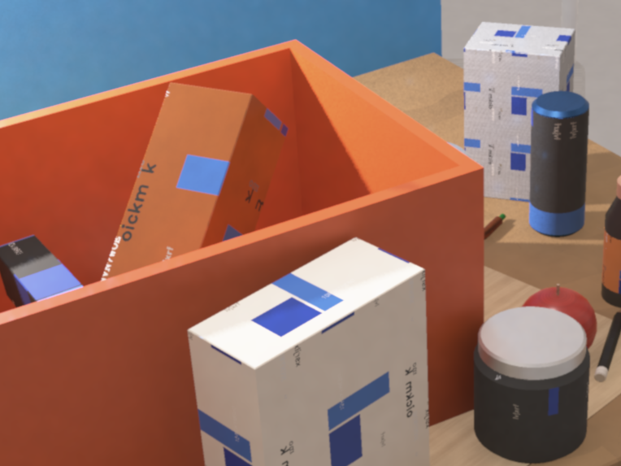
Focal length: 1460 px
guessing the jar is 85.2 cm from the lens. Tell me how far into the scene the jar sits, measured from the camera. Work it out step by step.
Physical size ~ 8.6 cm
Edges: (474, 385), (588, 385)
Size in pixels = 588 - 474 = 114 px
Distance from the camera = focal length * physical size / size in pixels = 1460 * 8.6 / 114 = 110.1 cm
